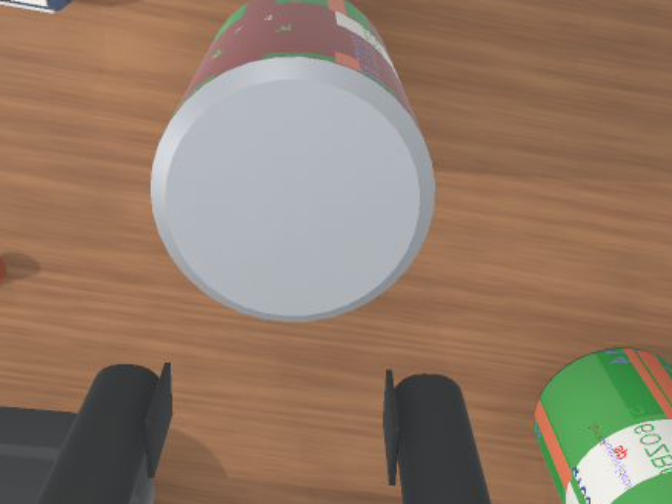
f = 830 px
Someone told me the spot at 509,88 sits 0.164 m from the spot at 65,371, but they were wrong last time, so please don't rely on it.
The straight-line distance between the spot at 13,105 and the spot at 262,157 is 0.158 m.
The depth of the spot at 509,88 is 0.303 m.
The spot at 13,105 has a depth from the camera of 0.3 m.
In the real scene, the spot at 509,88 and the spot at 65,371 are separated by 0.213 m, point to point.
